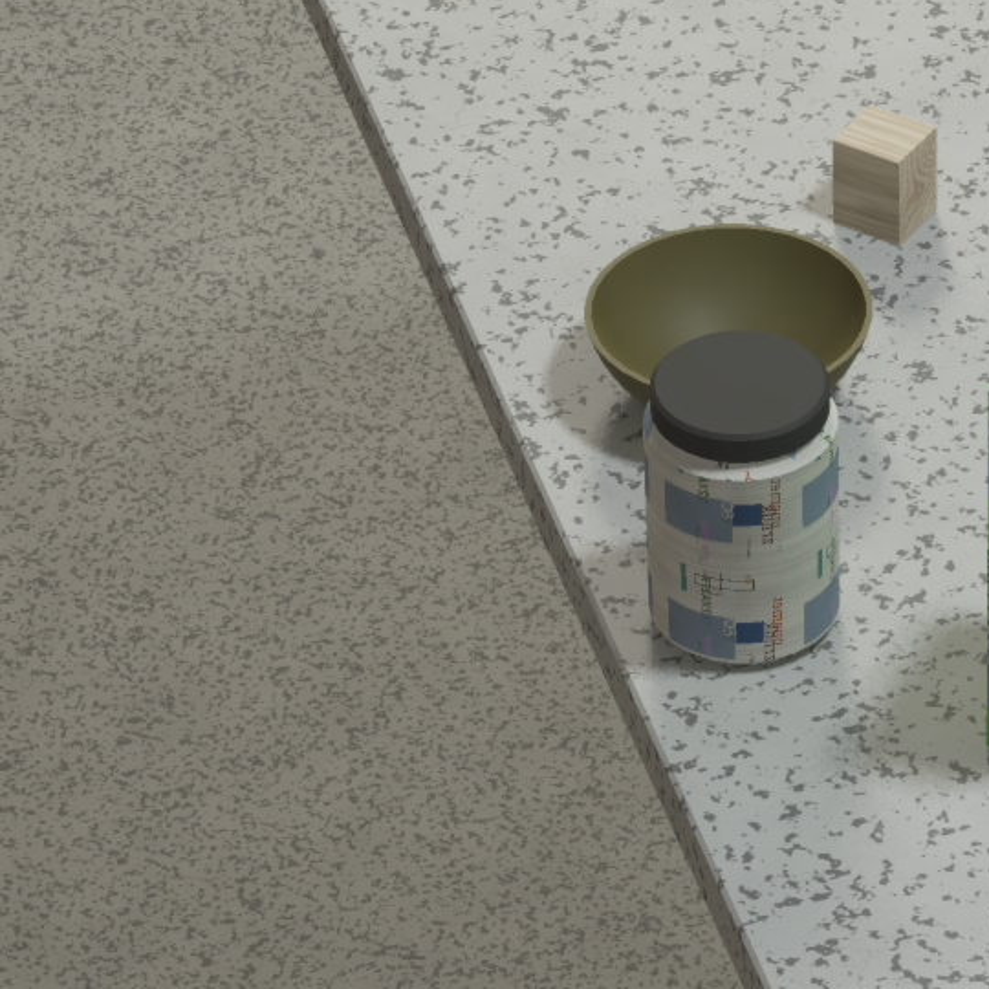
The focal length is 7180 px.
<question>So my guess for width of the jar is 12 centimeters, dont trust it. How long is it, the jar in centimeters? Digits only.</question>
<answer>14</answer>
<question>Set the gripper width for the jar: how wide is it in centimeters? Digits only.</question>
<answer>8</answer>
